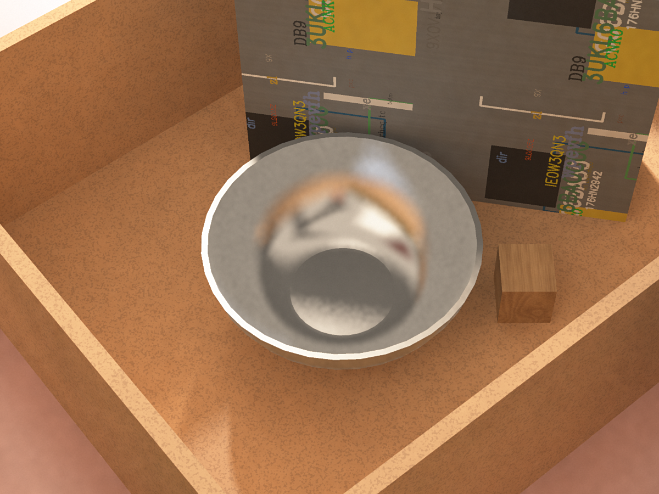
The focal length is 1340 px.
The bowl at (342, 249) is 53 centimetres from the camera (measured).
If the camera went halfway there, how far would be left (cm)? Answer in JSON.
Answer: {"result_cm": 26.5}
